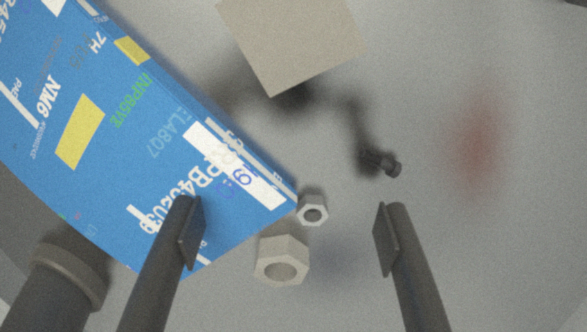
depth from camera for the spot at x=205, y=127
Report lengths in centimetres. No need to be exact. 13
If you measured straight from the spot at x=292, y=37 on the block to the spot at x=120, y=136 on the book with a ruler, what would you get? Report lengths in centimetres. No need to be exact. 10
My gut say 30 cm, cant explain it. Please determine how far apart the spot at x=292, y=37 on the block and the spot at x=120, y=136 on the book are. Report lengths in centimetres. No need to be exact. 10
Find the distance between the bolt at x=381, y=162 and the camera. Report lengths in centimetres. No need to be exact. 14
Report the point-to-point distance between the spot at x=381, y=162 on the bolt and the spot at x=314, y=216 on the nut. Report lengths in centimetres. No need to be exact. 5
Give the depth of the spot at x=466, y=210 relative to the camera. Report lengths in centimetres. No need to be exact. 17
